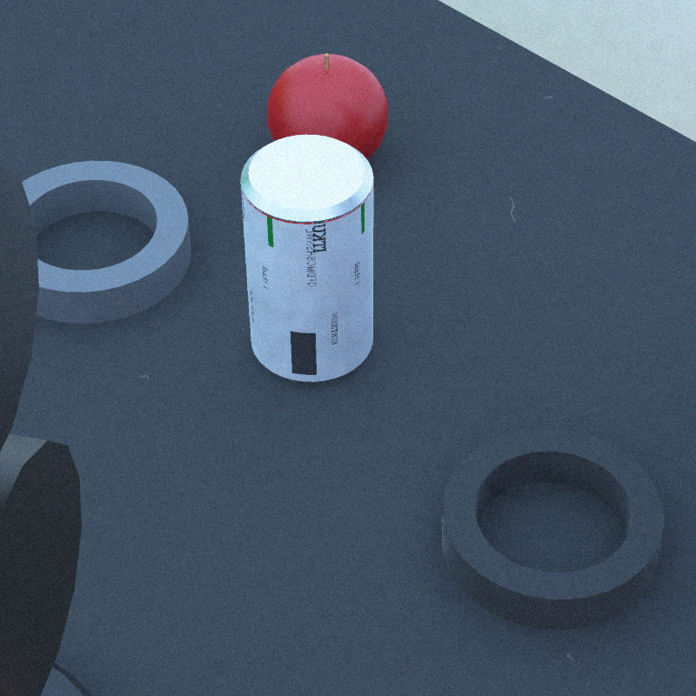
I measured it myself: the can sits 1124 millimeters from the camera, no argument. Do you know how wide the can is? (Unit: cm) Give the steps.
Depth = 112.4 cm, as given
Opposite edges: (245, 258), (372, 258)
Apparent size = 372 - 245 = 127 px
Focal length ≈ 1840 px
Physical size = depth · apparent size / focal length = 112.4 · 127 / 1840 = 7.8 cm
